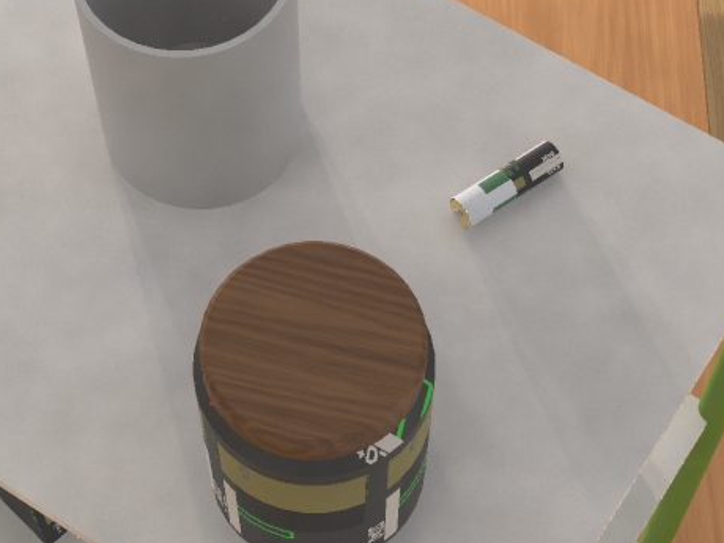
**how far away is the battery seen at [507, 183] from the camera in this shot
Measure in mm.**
766 mm

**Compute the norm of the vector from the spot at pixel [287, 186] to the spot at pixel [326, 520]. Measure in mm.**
180 mm

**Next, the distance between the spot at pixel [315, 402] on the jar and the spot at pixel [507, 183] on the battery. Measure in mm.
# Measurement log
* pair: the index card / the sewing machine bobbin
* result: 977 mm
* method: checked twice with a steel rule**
195 mm

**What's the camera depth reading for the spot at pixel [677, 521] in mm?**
1119 mm

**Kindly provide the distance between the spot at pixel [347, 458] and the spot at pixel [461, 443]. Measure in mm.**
121 mm

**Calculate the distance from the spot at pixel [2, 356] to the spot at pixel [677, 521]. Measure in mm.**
520 mm

